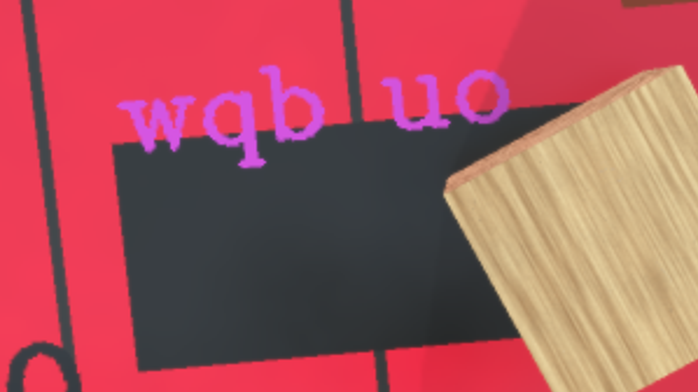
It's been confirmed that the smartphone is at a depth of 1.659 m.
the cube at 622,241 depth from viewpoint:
0.226 m
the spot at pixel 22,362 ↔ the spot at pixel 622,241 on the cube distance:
0.147 m
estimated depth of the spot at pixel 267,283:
0.285 m
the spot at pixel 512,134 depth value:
0.277 m
